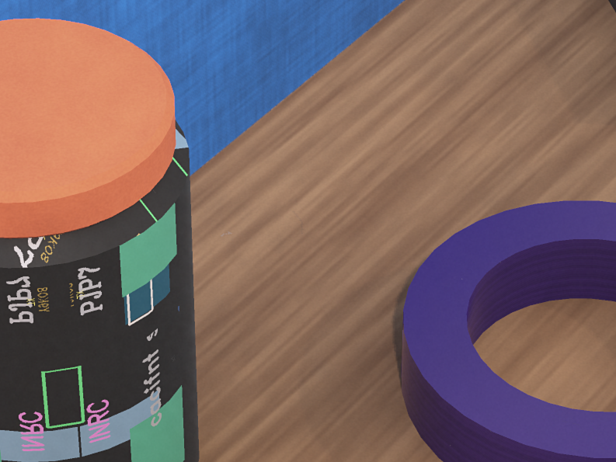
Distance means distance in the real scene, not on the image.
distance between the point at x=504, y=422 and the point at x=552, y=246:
81 mm.
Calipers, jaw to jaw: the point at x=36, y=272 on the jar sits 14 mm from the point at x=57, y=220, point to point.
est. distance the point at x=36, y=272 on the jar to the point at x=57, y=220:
14 mm.
